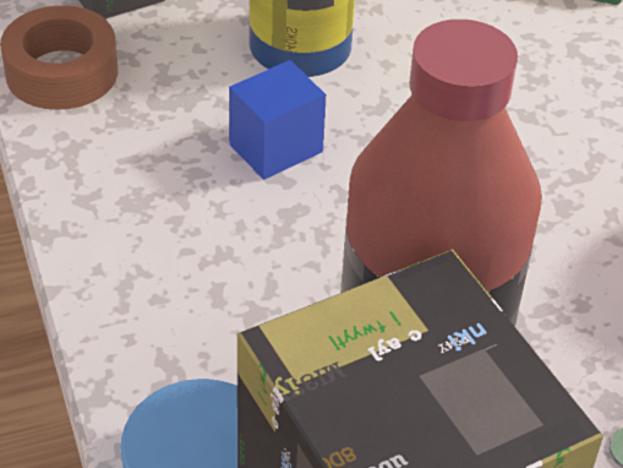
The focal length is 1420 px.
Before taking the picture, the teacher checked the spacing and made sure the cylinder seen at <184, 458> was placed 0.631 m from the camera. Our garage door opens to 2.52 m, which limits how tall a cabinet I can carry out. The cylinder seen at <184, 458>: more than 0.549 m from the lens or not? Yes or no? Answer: Yes.
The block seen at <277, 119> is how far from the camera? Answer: 0.765 m.
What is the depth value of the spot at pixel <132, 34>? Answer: 0.875 m.
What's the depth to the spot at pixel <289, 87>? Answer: 0.78 m.
